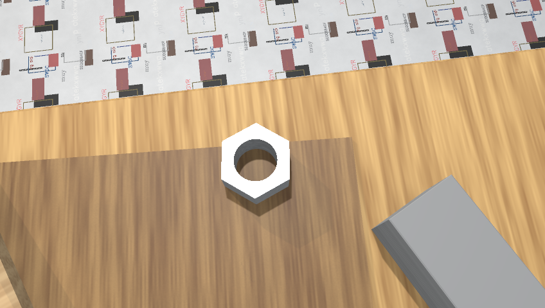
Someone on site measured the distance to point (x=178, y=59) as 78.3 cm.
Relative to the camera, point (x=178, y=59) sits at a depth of 78.3 cm.
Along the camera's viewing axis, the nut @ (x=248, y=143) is 18.7 cm out.
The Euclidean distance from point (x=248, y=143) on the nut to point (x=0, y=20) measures 80.2 cm.
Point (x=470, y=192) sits 19.4 cm from the camera.
